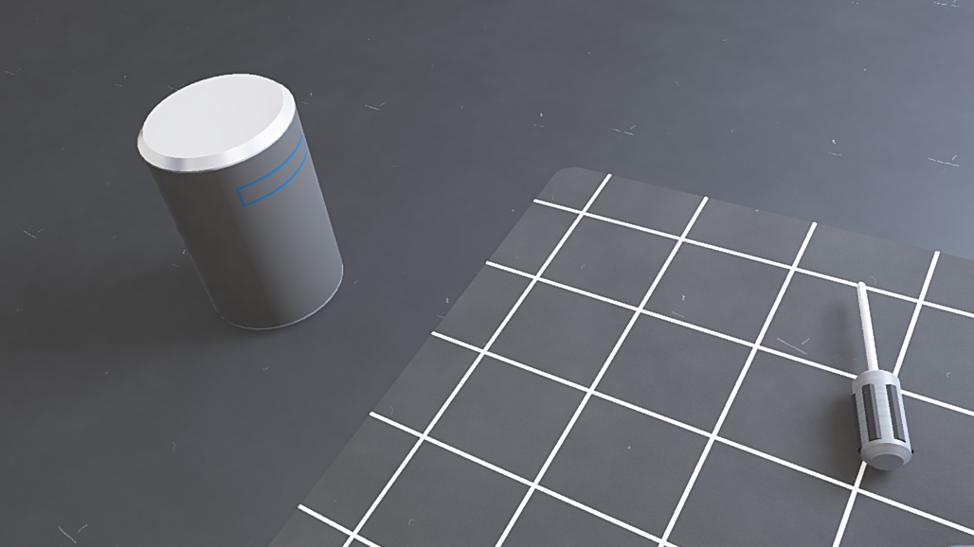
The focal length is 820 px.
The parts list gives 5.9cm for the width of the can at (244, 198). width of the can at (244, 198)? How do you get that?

Physical size = 5.9 cm, as given
So the width is 5.9 cm.
